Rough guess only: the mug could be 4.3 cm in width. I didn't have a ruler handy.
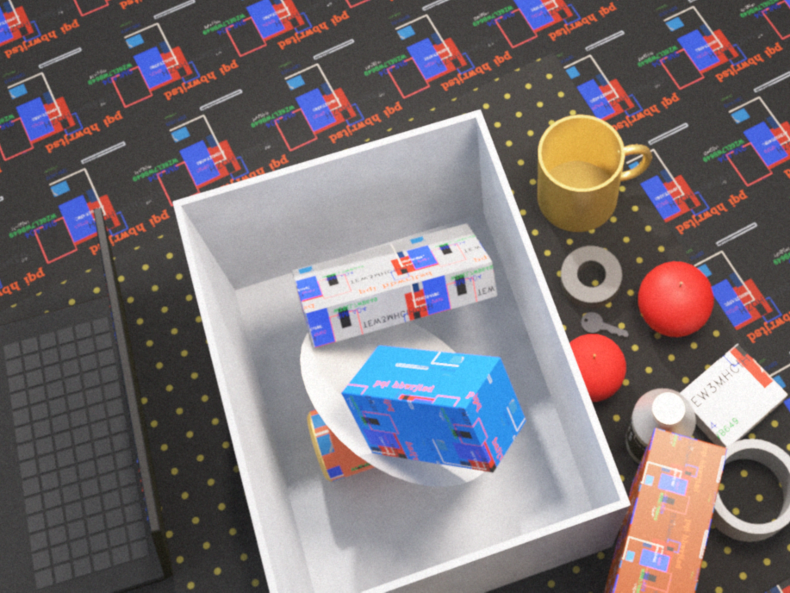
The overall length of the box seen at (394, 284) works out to 18.1 cm.
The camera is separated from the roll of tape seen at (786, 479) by 115.7 cm.
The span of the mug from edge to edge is 10.4 cm.
